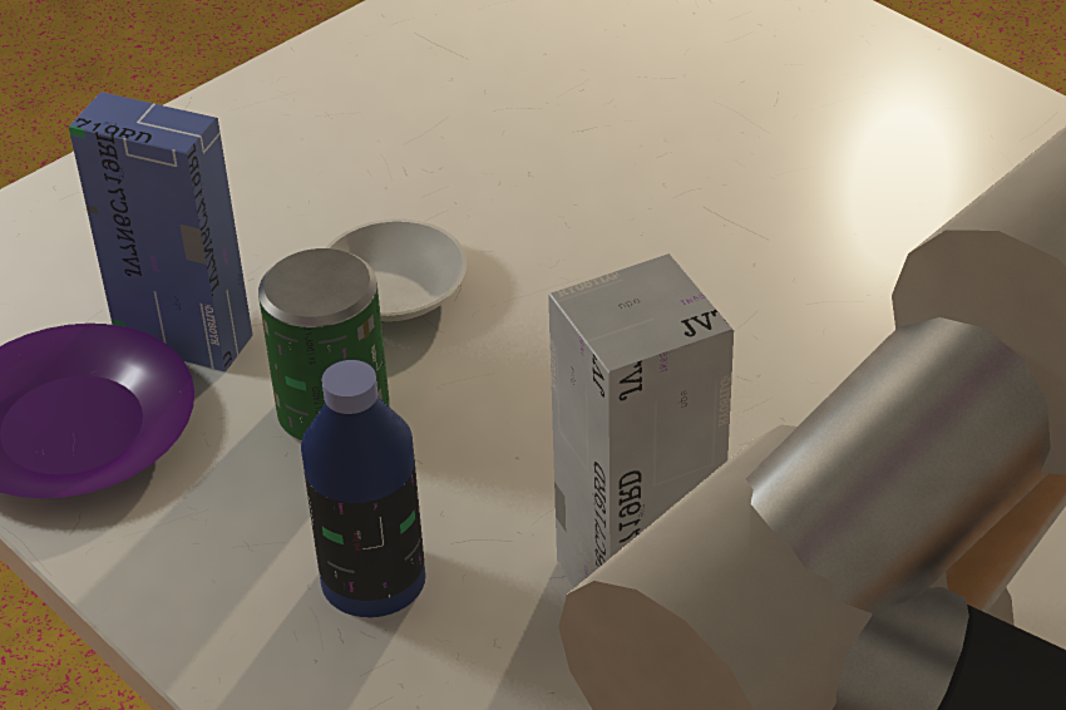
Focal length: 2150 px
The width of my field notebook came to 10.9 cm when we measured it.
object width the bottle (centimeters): 6.2
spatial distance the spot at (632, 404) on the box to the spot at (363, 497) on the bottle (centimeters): 17.2
